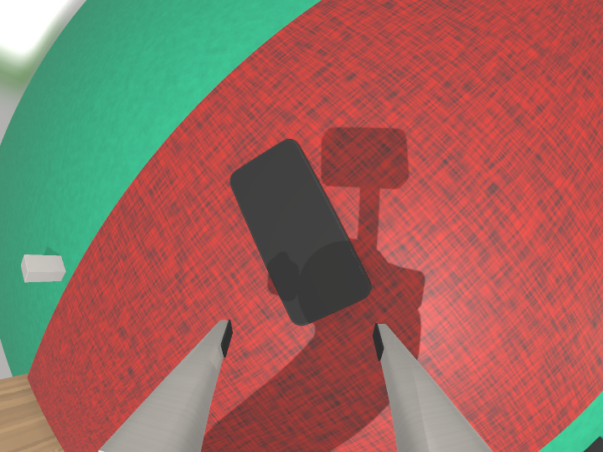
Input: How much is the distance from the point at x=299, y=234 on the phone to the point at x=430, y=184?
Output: 4.5 inches
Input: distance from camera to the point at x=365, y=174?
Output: 8.9 inches
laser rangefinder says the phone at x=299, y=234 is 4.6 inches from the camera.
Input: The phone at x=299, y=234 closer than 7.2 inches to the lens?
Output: yes
